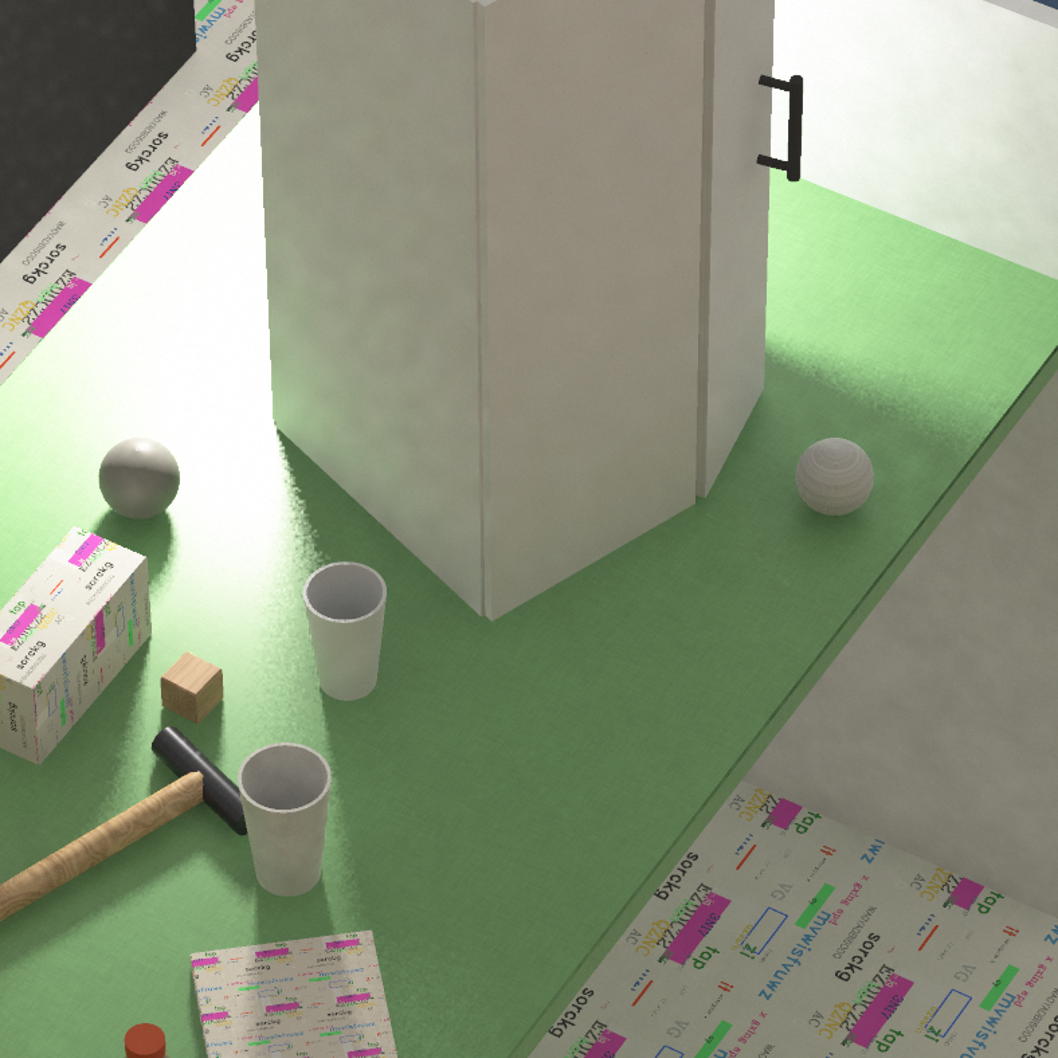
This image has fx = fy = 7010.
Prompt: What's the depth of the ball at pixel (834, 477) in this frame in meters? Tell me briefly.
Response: Maybe 5.64 meters.

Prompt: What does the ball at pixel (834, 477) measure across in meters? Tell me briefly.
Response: Looks like 0.06 meters.

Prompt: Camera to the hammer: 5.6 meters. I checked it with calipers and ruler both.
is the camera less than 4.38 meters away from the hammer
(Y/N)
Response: N

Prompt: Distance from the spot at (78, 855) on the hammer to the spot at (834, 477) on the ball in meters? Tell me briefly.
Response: Straight line: 0.73 meters.

